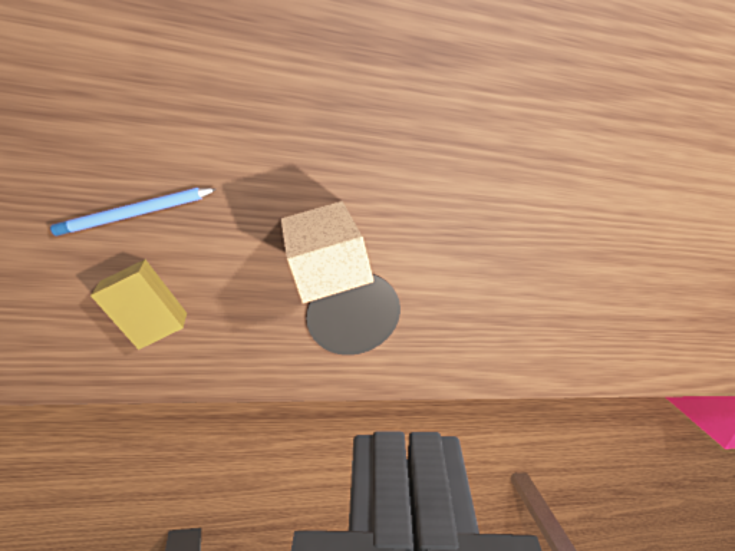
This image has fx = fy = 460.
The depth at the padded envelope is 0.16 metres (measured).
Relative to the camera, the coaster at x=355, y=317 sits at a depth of 0.5 metres.
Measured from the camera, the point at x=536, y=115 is 0.45 metres away.
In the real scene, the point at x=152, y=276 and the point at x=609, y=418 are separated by 2.03 metres, point to point.
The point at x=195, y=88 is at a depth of 0.37 metres.
